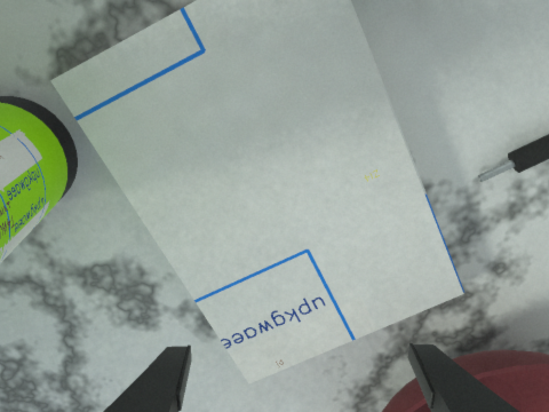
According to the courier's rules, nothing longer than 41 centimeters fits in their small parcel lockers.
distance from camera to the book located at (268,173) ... 22.2 centimeters
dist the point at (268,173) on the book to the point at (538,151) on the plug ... 12.8 centimeters
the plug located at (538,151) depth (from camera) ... 23.2 centimeters
